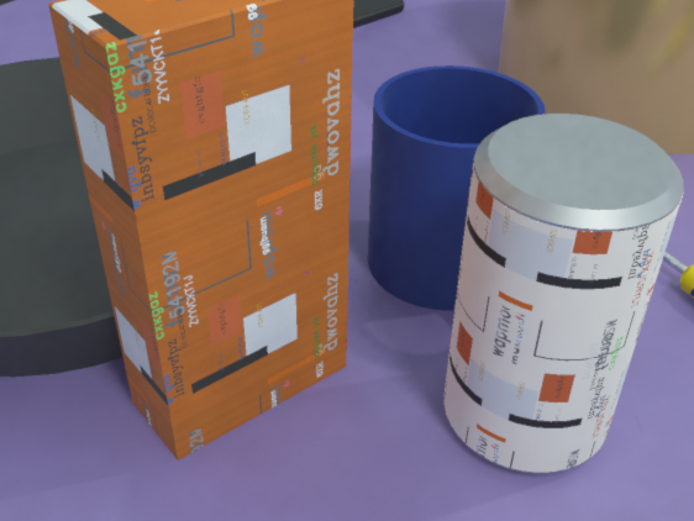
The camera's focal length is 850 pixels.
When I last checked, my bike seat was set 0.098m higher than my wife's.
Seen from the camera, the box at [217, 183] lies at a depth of 0.266m.
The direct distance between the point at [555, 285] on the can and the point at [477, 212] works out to 0.034m.
